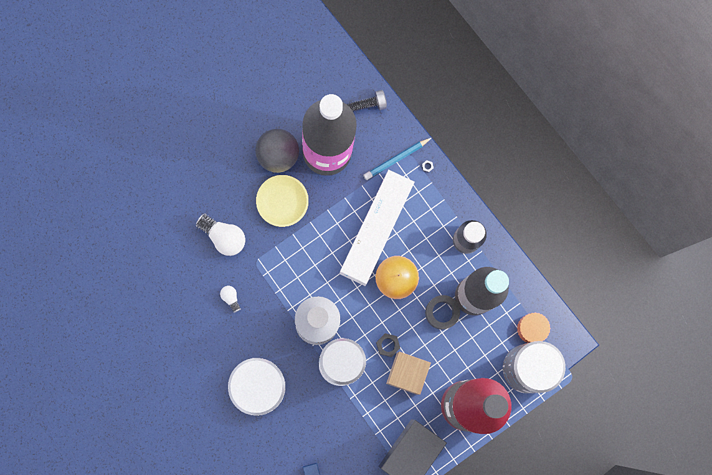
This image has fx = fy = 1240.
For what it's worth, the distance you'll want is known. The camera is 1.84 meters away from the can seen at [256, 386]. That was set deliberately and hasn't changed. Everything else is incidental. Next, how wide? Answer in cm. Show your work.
Distance = 184.0 cm (your figure)
Edges: (236, 406), (276, 366)
Apparent size = sqrt((276 - 236)^2 + (406 - 366)^2) = 57 px
True size = distance * apparent size / focal length = 184.0 * 57 / 1240 = 8.5 cm
